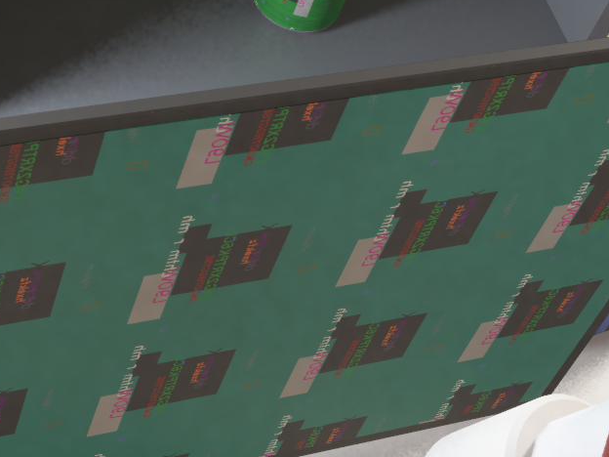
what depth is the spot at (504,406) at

Its depth is about 48.3 in.

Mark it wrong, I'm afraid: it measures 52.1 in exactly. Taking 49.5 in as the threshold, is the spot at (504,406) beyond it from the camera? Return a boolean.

true

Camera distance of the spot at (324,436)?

49.5 in.

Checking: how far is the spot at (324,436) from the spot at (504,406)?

5.4 in

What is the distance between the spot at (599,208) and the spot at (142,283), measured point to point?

I get 10.9 in.

